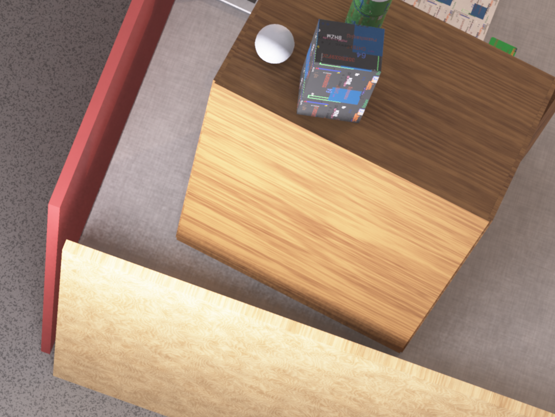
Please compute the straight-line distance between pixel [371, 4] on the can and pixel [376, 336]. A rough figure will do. Roughly 0.8m in a straight line.
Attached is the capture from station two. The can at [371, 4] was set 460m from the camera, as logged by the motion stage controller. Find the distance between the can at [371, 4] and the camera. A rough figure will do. I think there's been a mix-up: it looks like 2.6m, not 460m.
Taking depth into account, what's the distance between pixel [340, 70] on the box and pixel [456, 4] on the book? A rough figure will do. The distance is about 1m.
